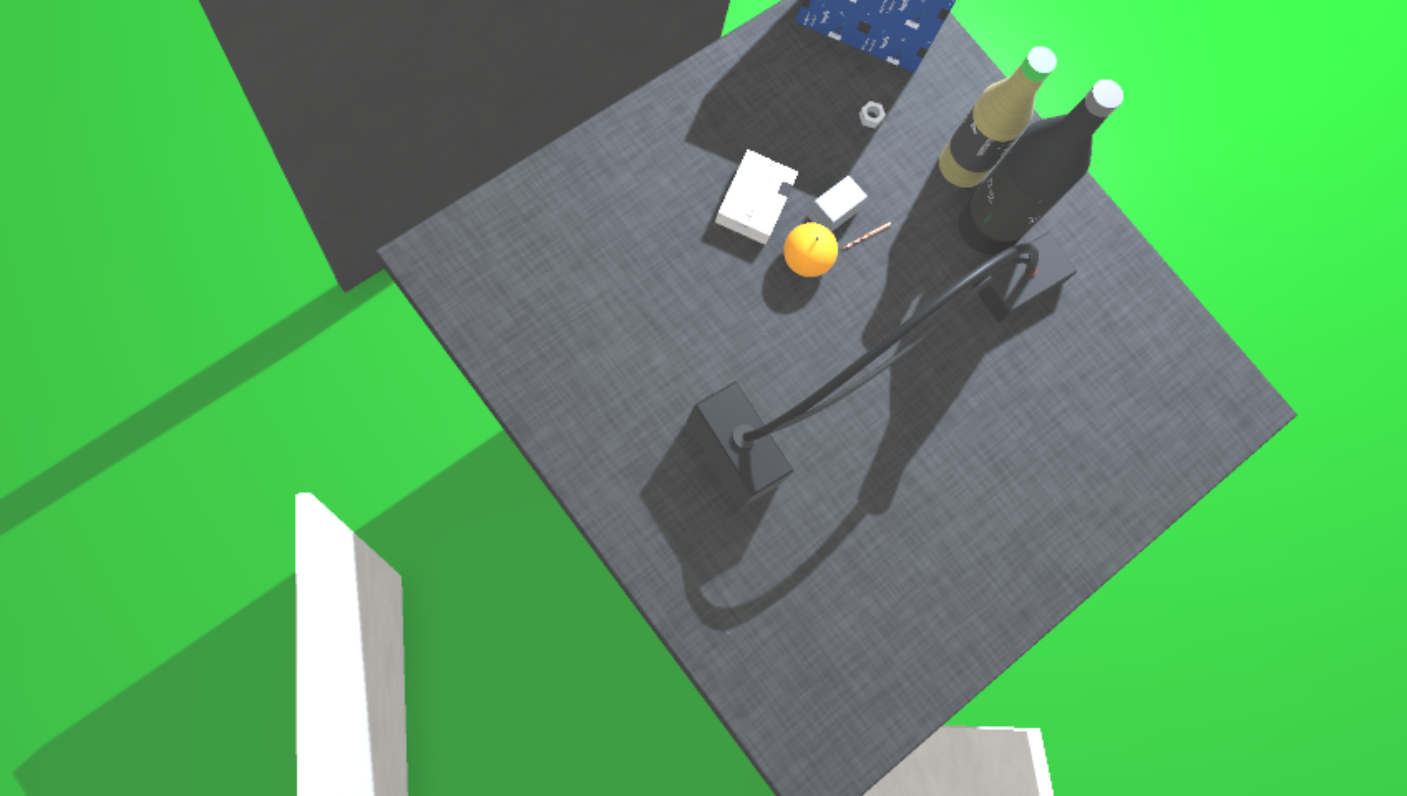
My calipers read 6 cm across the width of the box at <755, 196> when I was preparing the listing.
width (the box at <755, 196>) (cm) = 6
